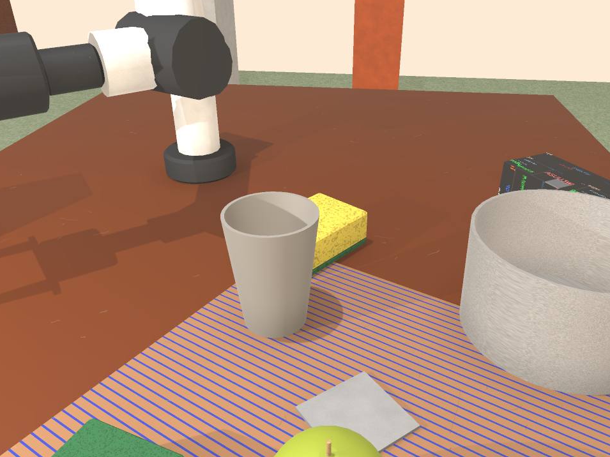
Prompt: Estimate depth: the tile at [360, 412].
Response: Its depth is about 38.7 cm.

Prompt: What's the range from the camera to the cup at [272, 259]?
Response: Maybe 41.2 cm.

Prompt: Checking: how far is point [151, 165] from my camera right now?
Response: I'd estimate 80.9 cm.

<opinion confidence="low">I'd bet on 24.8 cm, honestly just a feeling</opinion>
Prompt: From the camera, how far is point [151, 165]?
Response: Around 80.9 cm.

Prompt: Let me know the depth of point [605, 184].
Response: Looks like 55.5 cm.

